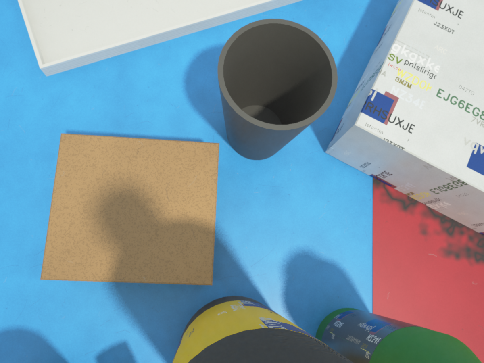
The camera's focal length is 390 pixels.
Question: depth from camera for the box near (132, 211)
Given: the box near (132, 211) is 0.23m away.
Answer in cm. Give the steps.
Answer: Distance = 23.0 cm (your figure)
So the depth is 23.0 cm.
